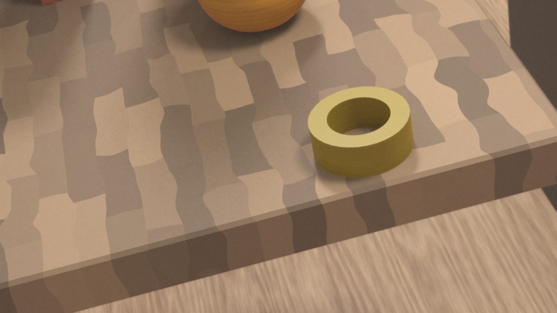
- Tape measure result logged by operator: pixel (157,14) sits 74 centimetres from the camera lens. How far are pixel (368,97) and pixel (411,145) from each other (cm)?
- 3.4 centimetres
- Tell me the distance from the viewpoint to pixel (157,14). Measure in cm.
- 74 centimetres
